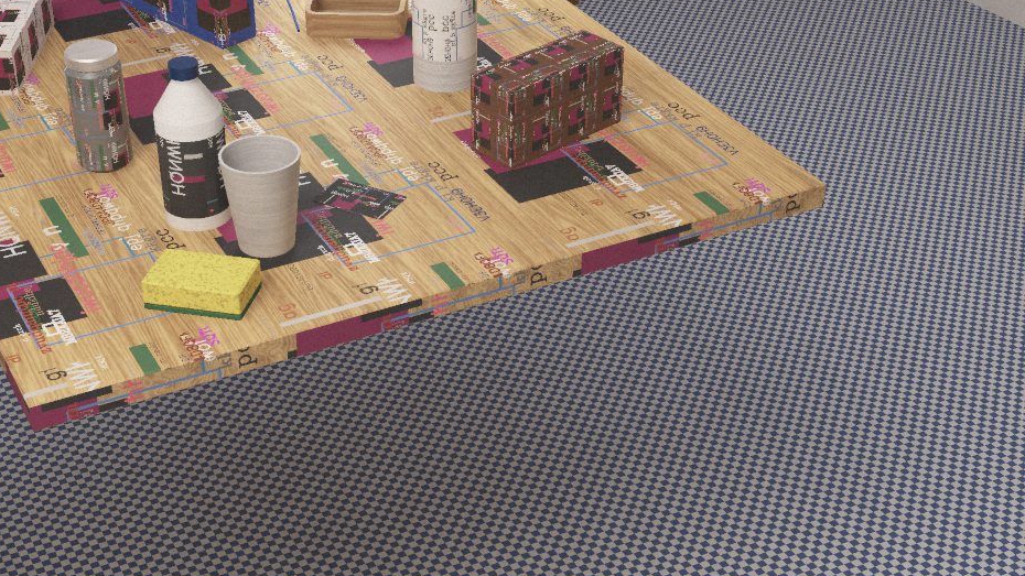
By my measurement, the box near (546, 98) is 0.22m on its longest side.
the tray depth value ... 2.61m
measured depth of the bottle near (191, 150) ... 2.01m
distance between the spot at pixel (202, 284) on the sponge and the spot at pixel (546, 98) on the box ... 0.54m
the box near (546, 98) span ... 0.22m
